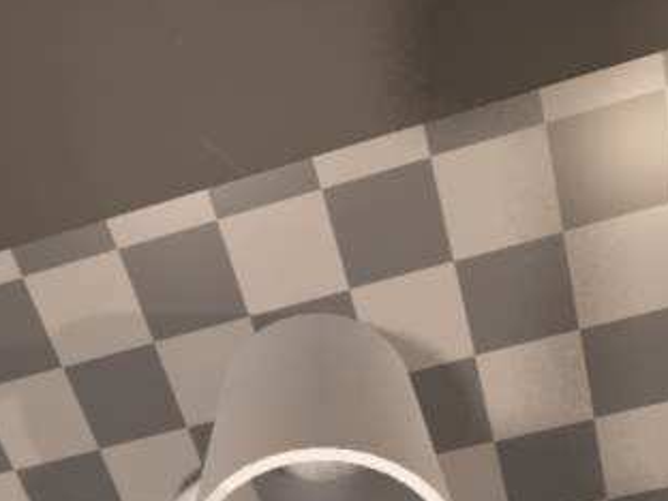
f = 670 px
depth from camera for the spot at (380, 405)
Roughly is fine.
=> 0.17 m
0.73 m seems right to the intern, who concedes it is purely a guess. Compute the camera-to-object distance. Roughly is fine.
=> 0.17 m
